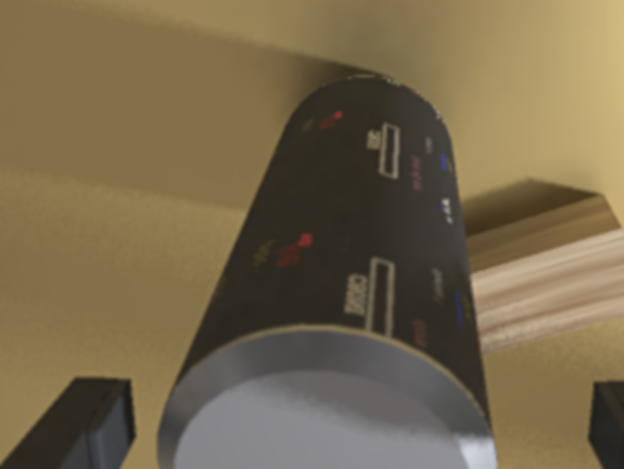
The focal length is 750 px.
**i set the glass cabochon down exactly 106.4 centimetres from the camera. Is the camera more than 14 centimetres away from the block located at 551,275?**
Yes

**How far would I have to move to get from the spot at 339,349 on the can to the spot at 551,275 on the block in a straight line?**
Approx. 13.2 centimetres

